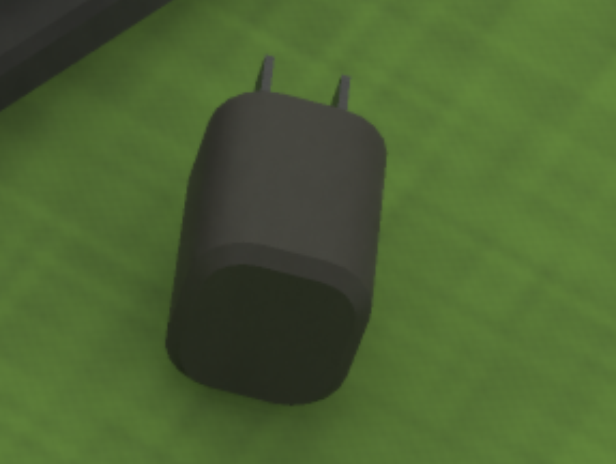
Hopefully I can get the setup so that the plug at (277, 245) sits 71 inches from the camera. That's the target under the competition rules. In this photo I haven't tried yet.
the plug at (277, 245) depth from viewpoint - 30.3 inches
